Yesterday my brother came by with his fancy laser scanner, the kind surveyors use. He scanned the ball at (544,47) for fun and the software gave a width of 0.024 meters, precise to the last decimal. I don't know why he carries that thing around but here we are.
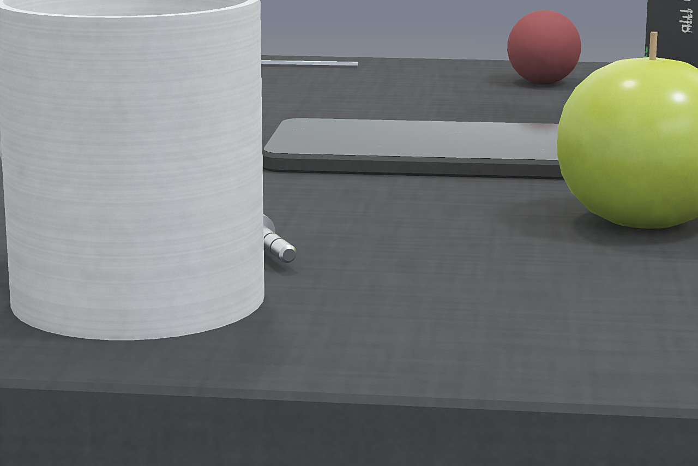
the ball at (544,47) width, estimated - 0.024 meters
